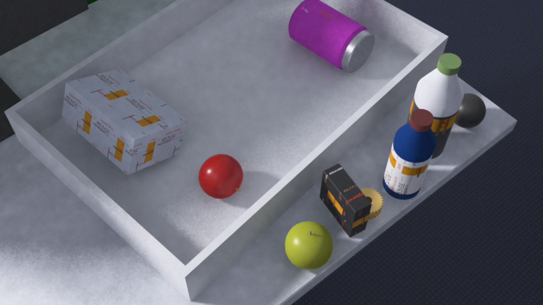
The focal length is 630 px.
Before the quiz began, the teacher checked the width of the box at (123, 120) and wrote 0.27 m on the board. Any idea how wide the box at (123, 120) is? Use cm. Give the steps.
Physical span = 27.0 cm (from the question)
So the width is 27.0 cm.
